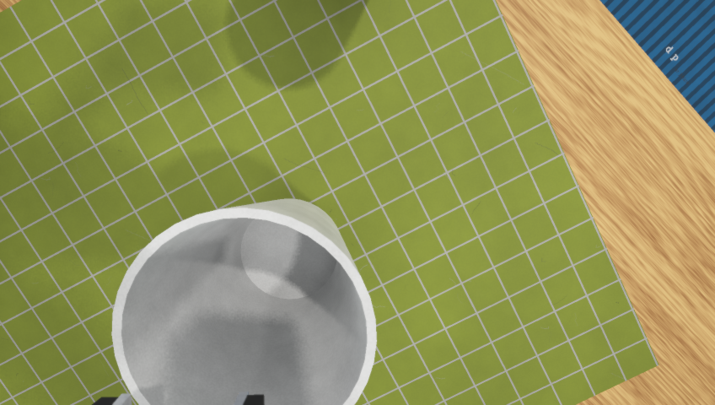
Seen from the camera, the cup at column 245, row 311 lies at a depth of 22.2 cm.
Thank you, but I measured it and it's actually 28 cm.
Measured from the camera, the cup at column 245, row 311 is 28 cm away.
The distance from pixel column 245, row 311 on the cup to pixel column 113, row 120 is 15.5 cm.
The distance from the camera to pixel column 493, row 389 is 33.1 cm.
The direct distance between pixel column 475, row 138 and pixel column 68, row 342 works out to 32 cm.
